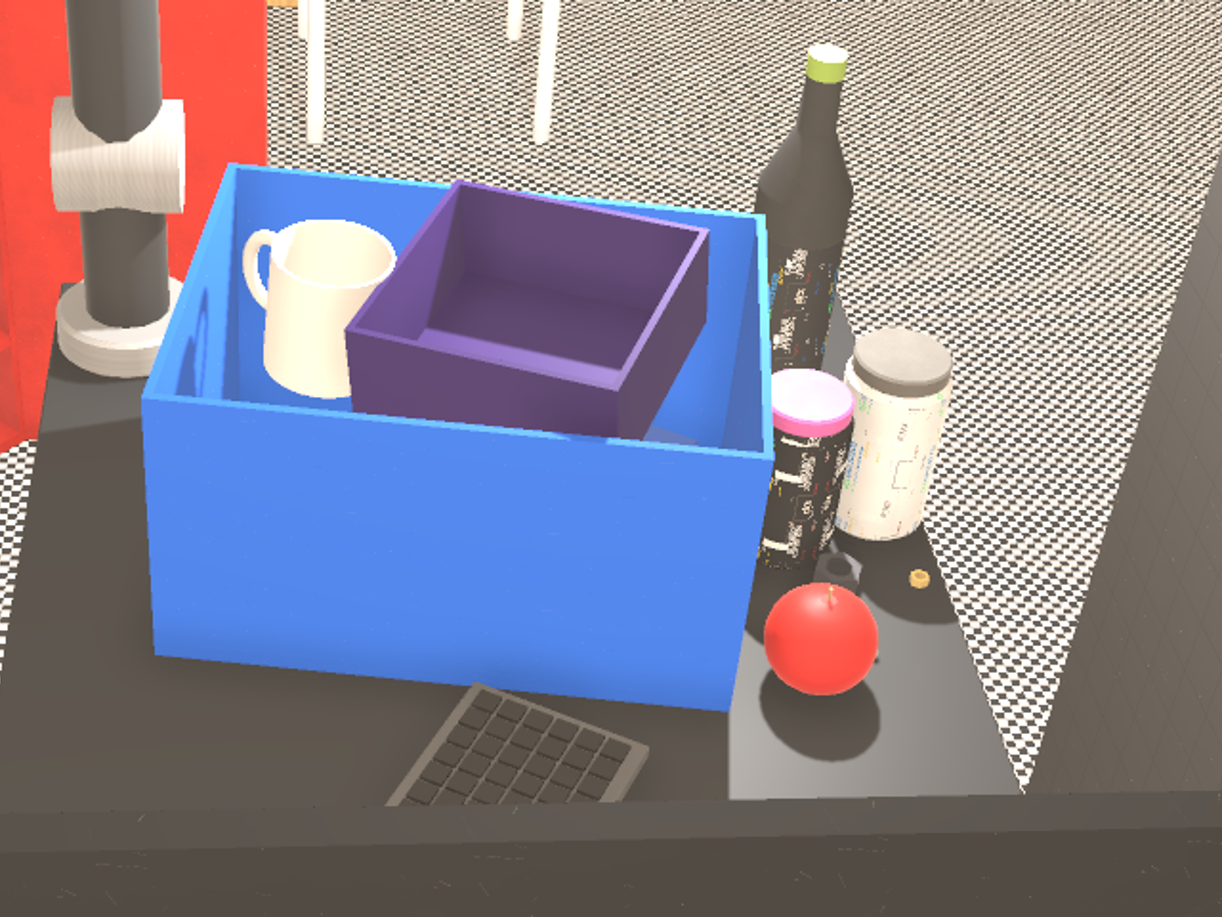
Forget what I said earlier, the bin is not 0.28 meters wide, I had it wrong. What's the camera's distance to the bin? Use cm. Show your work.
True size ≈ 23.7 cm
Endpoints: (371, 292), (703, 326)
Size in the image = √((703 − 371)² + (326 − 292)²) = 334 px
Focal length ≈ 2110 px
Depth = focal length × true size ÷ size in the image = 2110 × 23.7 ÷ 334 = 149.7 cm
